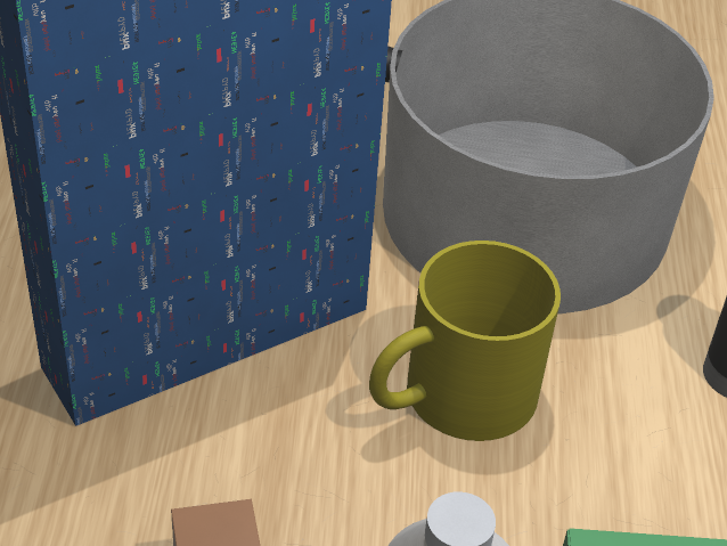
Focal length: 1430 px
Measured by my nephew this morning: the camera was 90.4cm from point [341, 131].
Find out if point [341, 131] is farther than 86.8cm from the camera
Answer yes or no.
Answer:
yes
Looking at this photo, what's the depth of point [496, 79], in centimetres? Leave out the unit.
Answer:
116.9
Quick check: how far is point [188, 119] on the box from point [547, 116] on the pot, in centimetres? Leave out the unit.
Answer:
44.7
